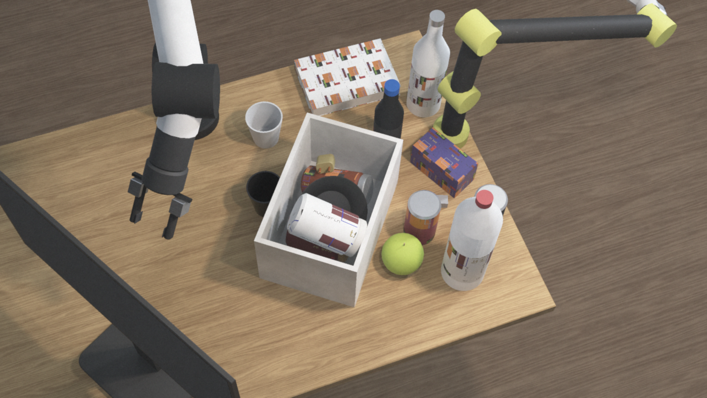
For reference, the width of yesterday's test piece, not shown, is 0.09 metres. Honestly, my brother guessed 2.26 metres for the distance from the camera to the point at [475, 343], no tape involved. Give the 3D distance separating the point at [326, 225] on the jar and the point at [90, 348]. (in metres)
0.52 metres

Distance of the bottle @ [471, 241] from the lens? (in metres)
1.73 metres

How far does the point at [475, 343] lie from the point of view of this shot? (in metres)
2.7 metres

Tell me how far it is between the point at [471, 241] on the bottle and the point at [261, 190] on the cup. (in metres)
0.49 metres

